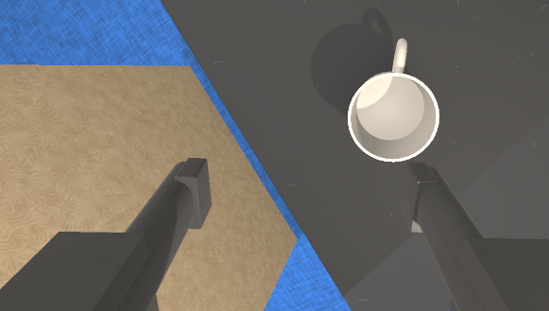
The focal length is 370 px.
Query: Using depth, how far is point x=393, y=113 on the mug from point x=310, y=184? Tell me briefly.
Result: Somewhere around 5.9 in.
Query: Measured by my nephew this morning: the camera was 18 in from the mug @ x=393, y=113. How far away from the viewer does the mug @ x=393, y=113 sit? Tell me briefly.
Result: That's 18 in.
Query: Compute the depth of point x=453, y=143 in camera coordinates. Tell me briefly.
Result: The camera is 17.7 in from point x=453, y=143.
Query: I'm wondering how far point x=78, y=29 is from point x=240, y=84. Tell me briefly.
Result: 40.6 in
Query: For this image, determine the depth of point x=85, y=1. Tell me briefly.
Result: That's 49.5 in.
